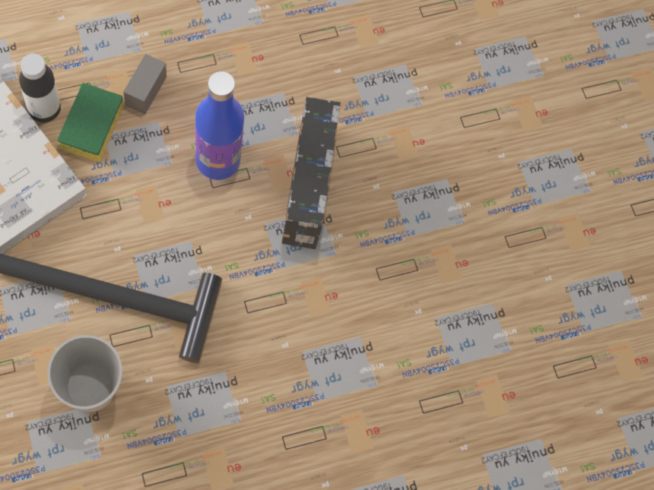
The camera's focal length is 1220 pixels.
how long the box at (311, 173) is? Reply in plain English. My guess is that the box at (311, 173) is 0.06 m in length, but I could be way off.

The longest visible dimension of the box at (311, 173) is 0.19 m.

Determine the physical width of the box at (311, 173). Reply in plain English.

Edge to edge, the box at (311, 173) spans 0.04 m.

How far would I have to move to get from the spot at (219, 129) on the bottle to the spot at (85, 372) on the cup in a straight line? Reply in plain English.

A string stretched from the spot at (219, 129) on the bottle to the spot at (85, 372) on the cup would measure 0.34 m.

